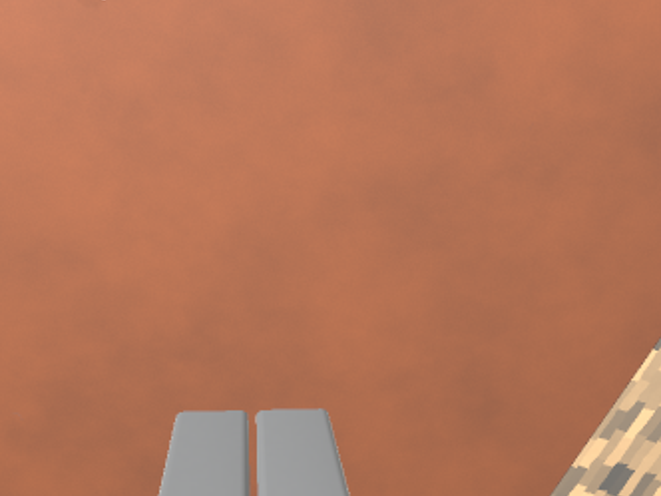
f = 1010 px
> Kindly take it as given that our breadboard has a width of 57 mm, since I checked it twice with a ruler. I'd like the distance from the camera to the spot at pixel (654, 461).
The spot at pixel (654, 461) has a depth from the camera of 1505 mm.
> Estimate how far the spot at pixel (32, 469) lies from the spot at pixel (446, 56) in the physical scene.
A straight line from the spot at pixel (446, 56) to the spot at pixel (32, 469) would be 277 mm long.
